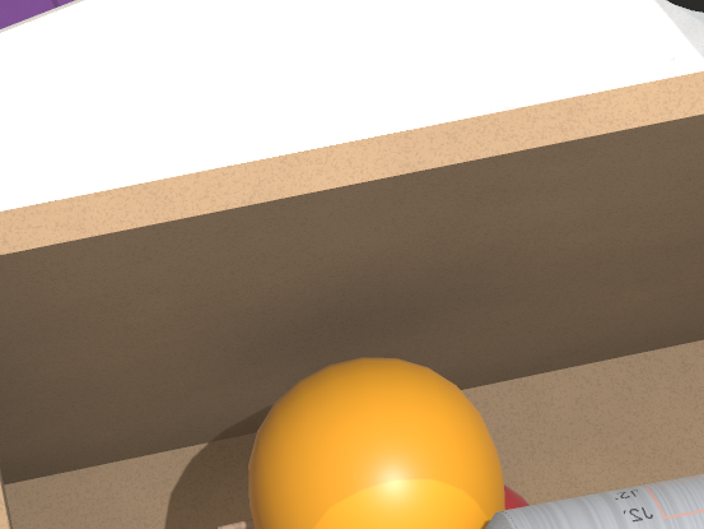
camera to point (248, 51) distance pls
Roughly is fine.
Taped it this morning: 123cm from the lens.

123cm

